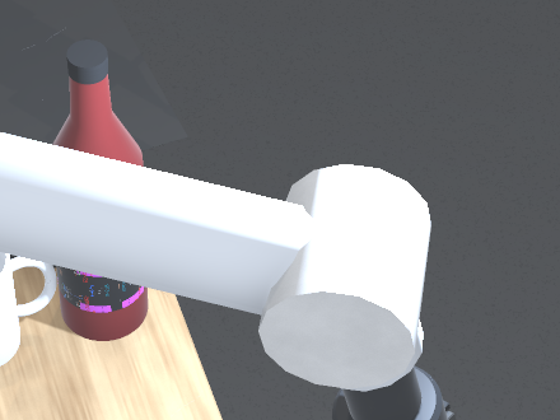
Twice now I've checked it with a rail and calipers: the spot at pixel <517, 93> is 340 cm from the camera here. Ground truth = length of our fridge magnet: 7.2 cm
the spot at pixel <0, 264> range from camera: 164.8 cm.
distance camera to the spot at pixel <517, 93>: 340 cm.
